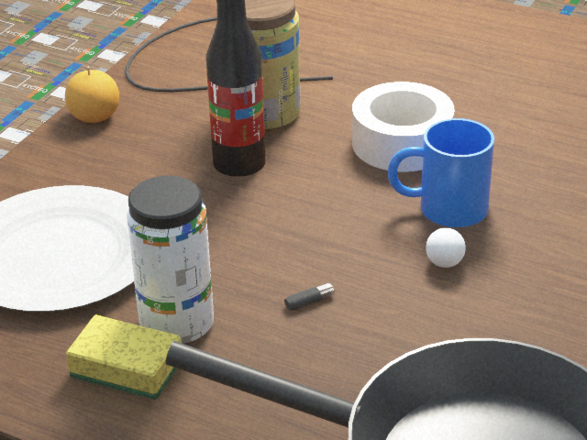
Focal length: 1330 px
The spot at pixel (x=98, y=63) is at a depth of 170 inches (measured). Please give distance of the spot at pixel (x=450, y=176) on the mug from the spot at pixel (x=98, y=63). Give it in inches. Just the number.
106.4
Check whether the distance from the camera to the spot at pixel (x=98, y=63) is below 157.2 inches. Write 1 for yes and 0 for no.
0
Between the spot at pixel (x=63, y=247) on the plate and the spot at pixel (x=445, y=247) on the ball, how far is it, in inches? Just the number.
20.4
